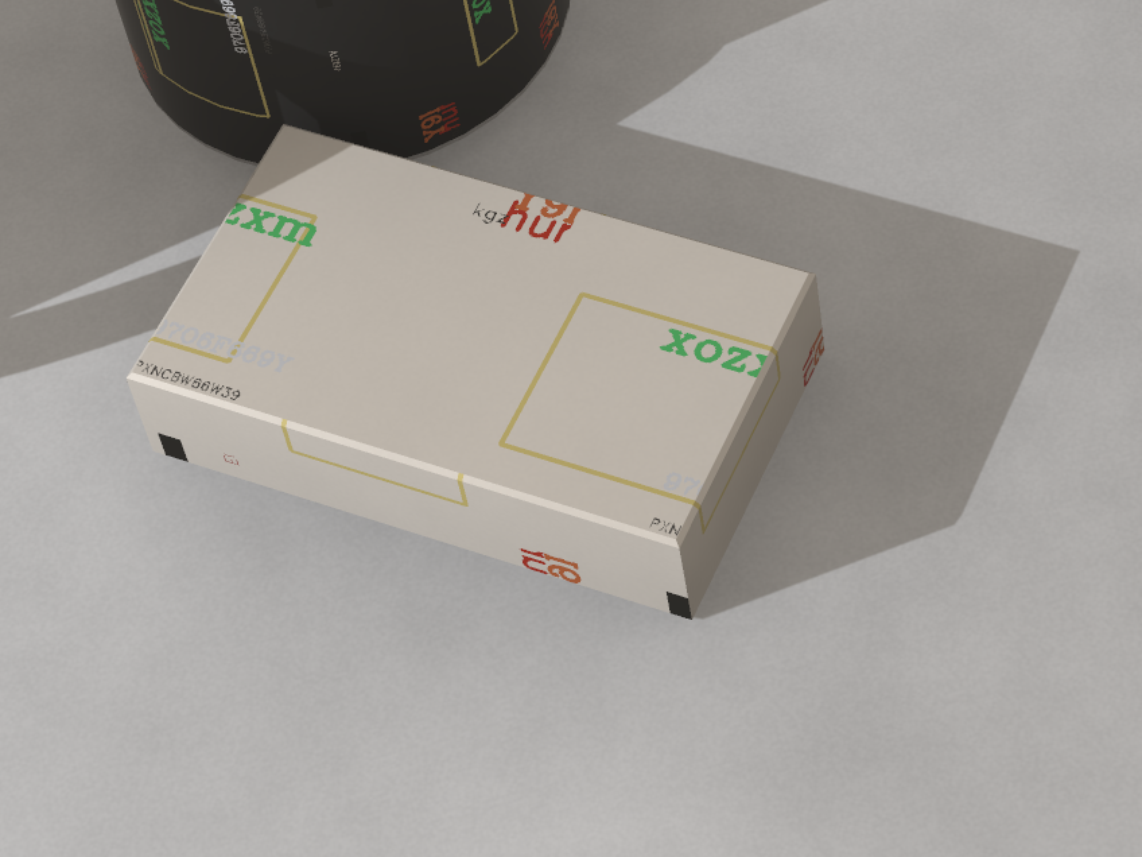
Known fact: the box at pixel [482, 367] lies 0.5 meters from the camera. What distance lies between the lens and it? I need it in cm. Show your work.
Distance = 50.0 cm (given)
There's nothing to calculate: the depth is 50.0 cm.
